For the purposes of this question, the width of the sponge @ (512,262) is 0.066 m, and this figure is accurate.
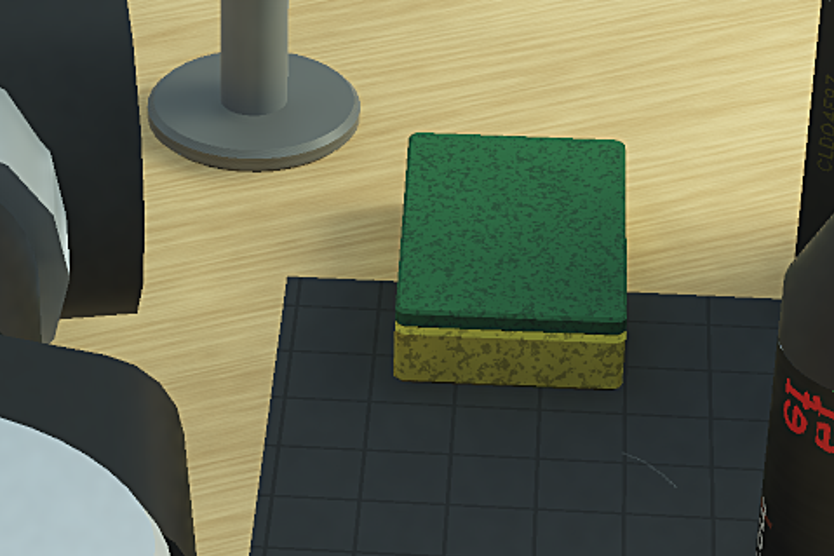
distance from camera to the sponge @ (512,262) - 1.153 m
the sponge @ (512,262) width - 0.066 m
